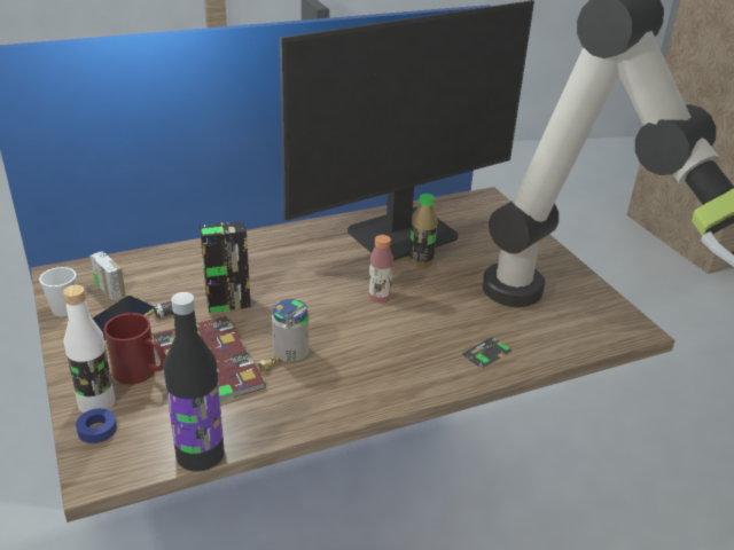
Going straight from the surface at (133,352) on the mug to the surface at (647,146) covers 0.94 metres.
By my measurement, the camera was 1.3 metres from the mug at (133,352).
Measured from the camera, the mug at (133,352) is 1.3 metres away.
